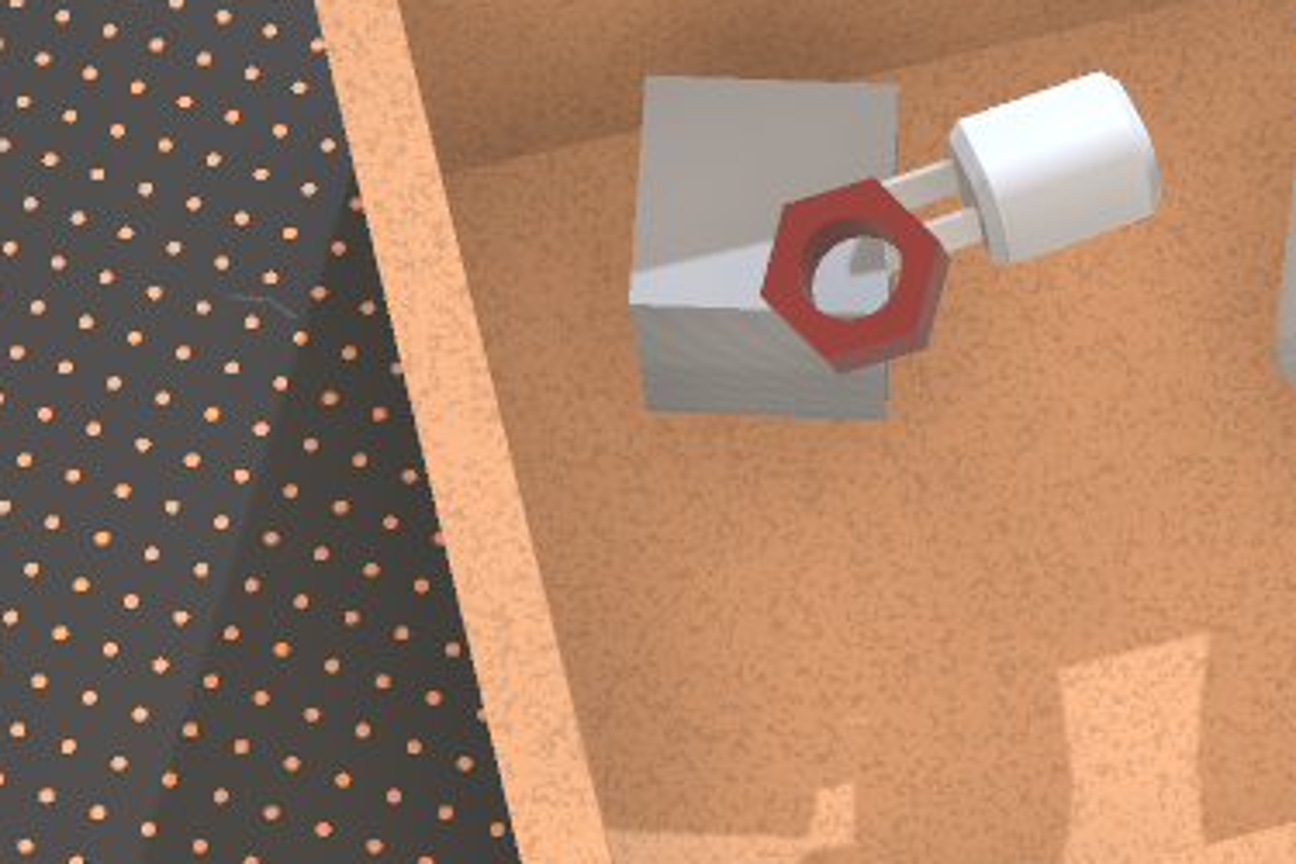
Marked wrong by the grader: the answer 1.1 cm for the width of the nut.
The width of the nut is 3.1 cm.
